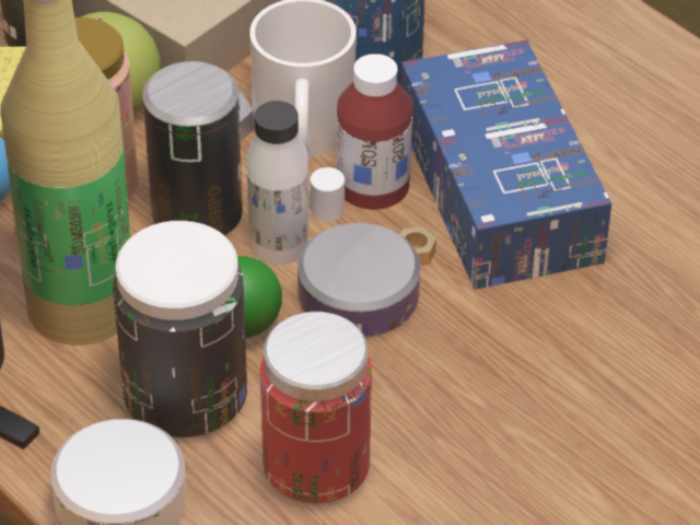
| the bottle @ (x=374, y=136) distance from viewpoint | 1.62 metres |
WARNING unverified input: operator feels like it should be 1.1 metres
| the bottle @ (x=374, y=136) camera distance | 1.62 metres |
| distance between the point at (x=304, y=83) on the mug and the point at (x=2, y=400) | 0.32 metres |
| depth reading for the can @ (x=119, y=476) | 1.45 metres |
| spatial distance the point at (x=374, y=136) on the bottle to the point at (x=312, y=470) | 0.28 metres |
